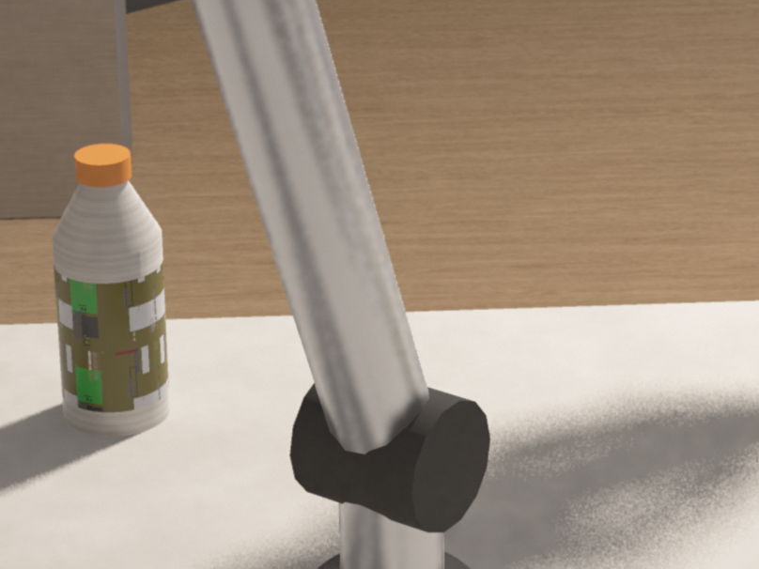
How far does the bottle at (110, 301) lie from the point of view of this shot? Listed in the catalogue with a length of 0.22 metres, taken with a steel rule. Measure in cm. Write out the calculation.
Actual size ≈ 22.0 cm (from the question)
Edges: (101, 144), (117, 435)
Size in the image = sqrt((117 - 101)^2 + (435 - 144)^2) = 291 px
Focal length ≈ 3000 px
Distance = focal length * actual size / size in the image = 3000 * 22.0 / 291 = 226.8 cm
